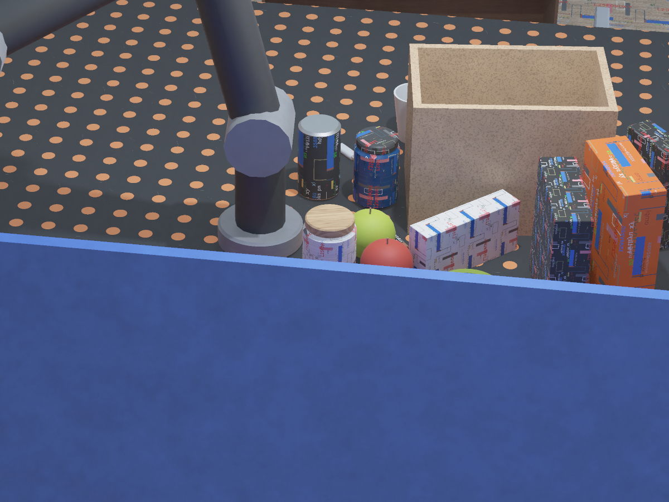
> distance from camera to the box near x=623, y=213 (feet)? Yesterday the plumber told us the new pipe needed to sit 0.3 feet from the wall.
About 9.2 feet.
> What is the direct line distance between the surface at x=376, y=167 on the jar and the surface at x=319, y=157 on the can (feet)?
About 0.3 feet.
